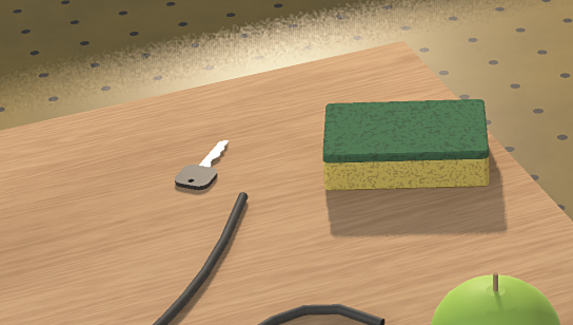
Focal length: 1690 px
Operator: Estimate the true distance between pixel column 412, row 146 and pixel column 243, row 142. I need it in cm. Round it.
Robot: 13 cm.
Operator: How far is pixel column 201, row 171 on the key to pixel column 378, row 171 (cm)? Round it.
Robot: 12 cm.
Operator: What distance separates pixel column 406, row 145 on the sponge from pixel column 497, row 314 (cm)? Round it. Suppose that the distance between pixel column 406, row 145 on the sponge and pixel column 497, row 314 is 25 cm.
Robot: 25 cm.
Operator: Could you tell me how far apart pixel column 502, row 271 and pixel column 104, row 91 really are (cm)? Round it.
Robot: 39 cm.
